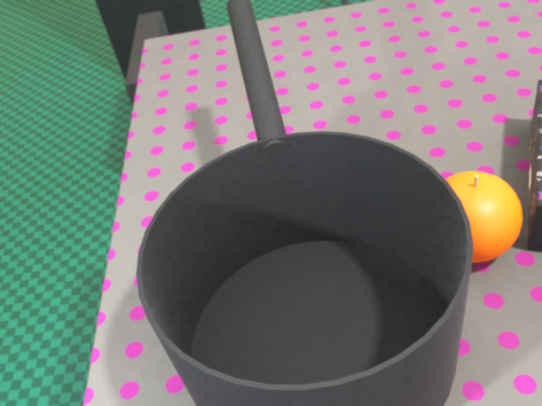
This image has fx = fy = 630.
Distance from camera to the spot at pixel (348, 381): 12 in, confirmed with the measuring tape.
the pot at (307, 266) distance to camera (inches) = 19.7
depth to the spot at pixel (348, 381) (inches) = 12
